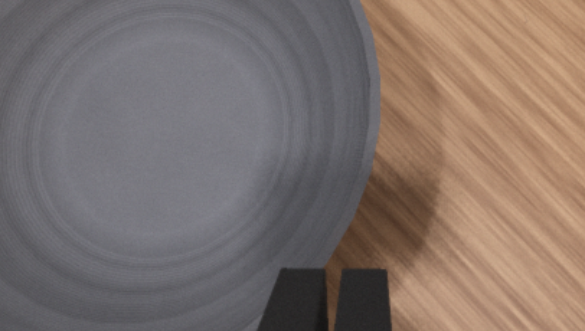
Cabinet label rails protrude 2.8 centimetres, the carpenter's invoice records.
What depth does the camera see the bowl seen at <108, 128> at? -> About 22.8 centimetres
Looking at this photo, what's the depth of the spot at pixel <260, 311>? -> About 17.1 centimetres
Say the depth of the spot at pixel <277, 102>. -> About 21.6 centimetres
